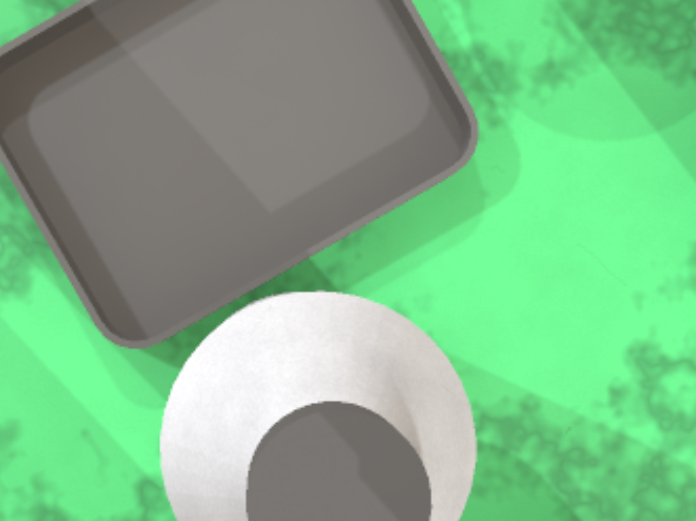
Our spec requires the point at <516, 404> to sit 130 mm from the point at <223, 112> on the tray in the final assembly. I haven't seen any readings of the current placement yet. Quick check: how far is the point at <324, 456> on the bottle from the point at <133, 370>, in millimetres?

185 mm

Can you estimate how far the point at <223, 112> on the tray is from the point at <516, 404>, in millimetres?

142 mm

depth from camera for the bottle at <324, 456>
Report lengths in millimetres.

154 mm

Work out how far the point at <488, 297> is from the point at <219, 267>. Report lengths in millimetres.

93 mm

